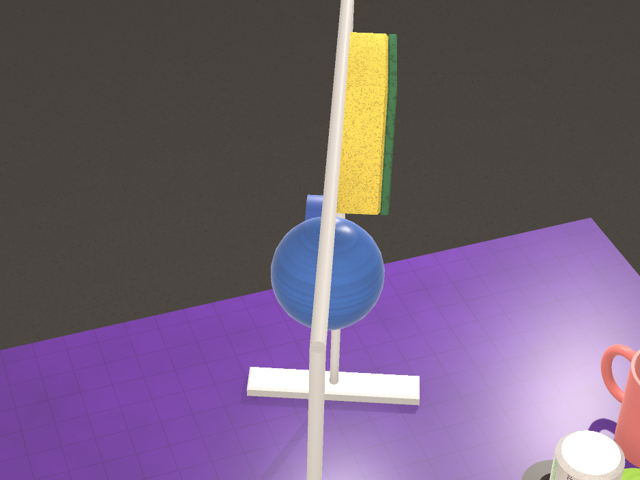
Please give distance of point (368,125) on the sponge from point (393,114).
Approx. 19mm
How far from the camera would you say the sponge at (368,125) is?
Approx. 899mm
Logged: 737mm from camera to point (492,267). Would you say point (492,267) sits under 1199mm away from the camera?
Yes
